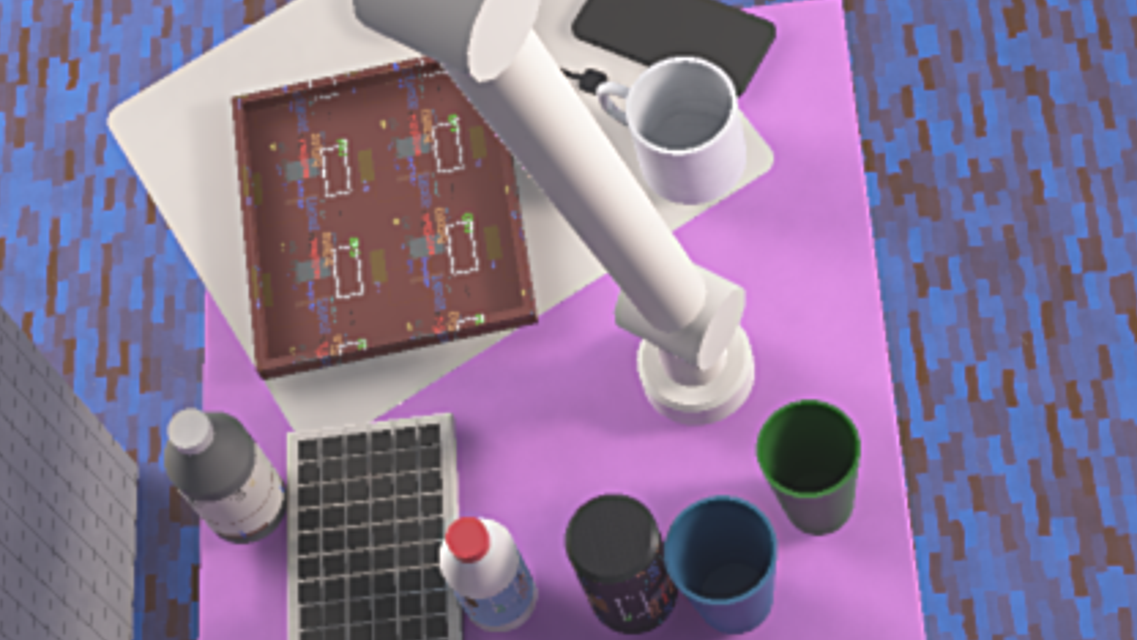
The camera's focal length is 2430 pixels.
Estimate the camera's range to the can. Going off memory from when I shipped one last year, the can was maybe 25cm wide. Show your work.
Physical span: about 6.2 cm
Opposite edges: (581, 584), (661, 544)
Apparent span = sqrt((661 - 581)^2 + (584 - 544)^2) = 89 px
Depth = focal length * physical span / apparent span = 2430 * 6.2 / 89 = 169.3 cm
